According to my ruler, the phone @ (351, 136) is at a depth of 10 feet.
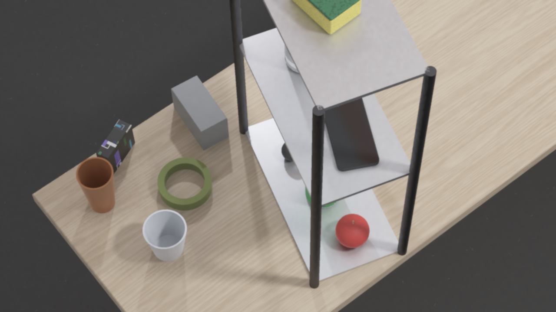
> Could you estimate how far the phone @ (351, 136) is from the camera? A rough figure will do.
In camera coordinates, the phone @ (351, 136) has a depth of 10 feet.
